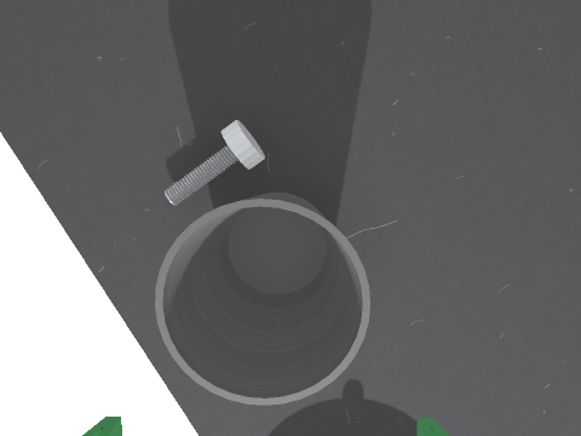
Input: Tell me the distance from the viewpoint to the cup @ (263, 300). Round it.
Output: 34 centimeters.
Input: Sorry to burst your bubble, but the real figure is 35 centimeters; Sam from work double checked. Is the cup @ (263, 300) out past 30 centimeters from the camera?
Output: yes
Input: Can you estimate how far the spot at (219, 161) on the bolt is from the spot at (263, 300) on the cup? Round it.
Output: It comes to 8 centimeters.
